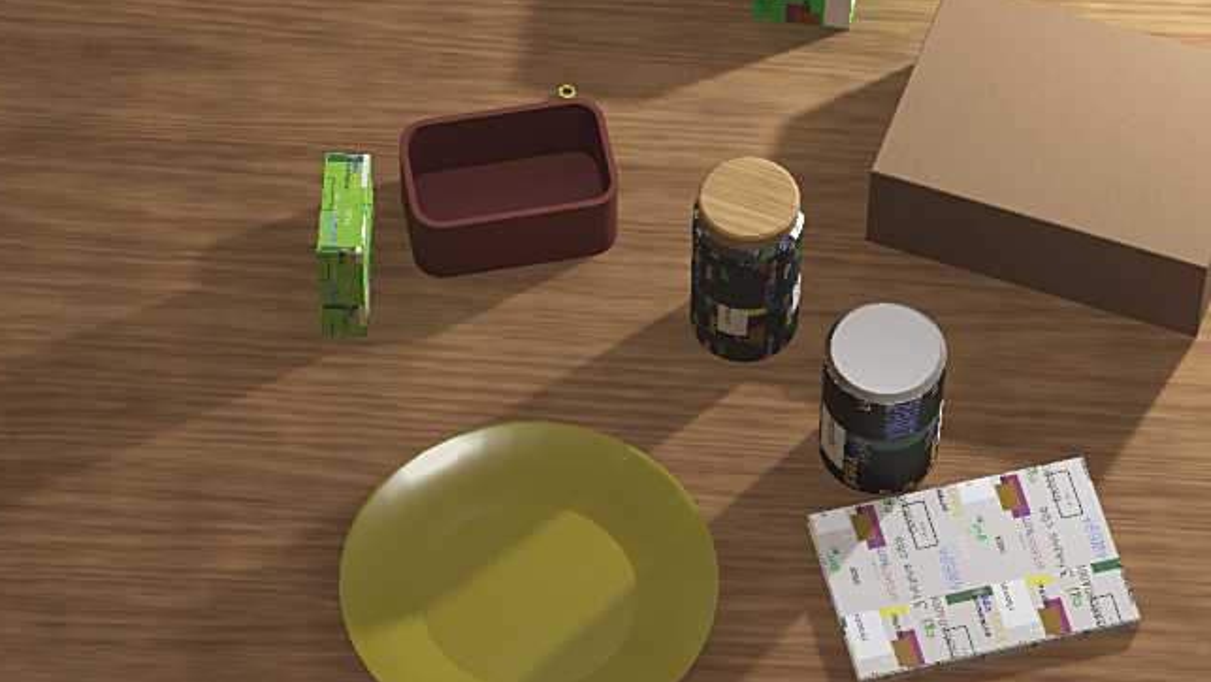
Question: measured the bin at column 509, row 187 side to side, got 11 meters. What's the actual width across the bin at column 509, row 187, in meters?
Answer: That 11 meters doesn't fit this picture. I'd estimate 0.14 meters.

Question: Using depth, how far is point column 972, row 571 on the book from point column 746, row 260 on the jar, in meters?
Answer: 0.23 meters

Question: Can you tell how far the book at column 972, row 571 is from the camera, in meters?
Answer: 3.46 meters

